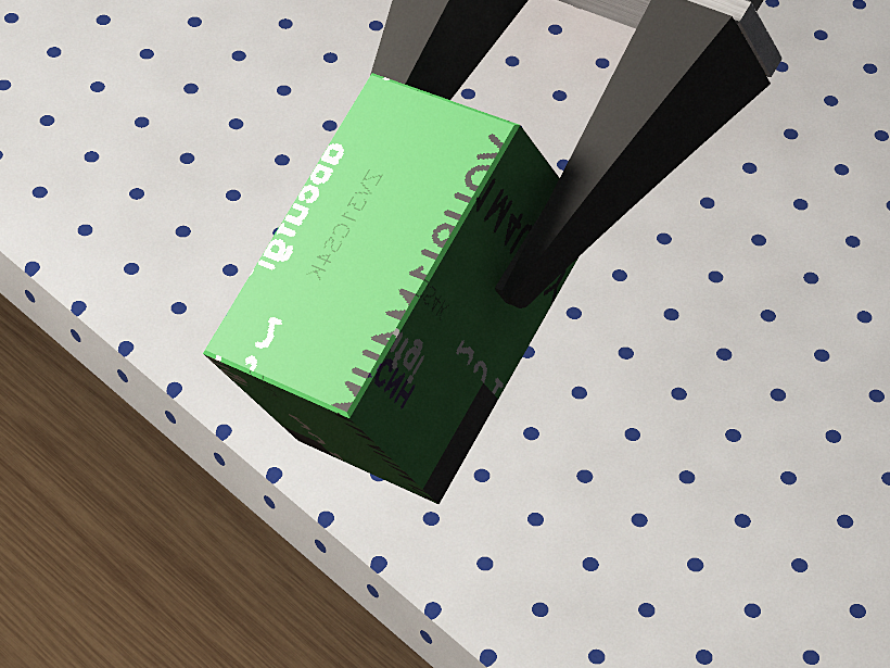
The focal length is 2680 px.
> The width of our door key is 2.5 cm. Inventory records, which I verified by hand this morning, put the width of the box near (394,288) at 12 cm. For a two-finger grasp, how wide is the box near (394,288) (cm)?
12 cm
